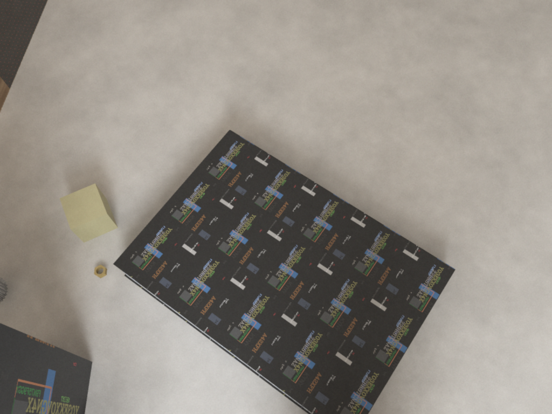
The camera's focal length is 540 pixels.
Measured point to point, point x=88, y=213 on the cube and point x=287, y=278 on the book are 7.1 inches apart.
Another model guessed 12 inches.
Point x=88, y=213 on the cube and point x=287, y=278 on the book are 7.1 inches apart.
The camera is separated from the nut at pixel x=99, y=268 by 18.6 inches.
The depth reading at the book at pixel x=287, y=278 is 17.1 inches.
